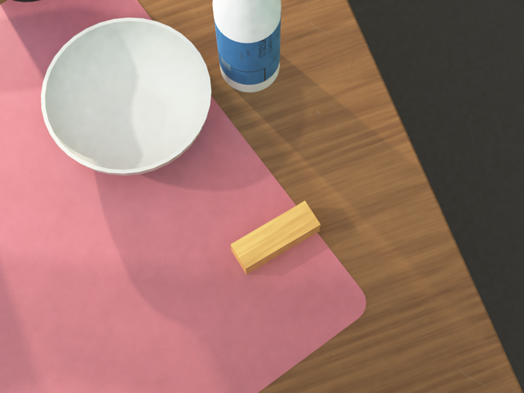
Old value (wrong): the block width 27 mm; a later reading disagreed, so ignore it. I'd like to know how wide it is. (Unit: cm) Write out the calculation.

Depth ≈ 71.2 cm
Edges: (267, 223), (284, 251)
Apparent span = √((284 - 267)² + (251 - 223)²) = 33 px
Focal length ≈ 900 px
Actual span = depth × apparent span / focal length = 71.2 × 33 / 900 = 2.6 cm
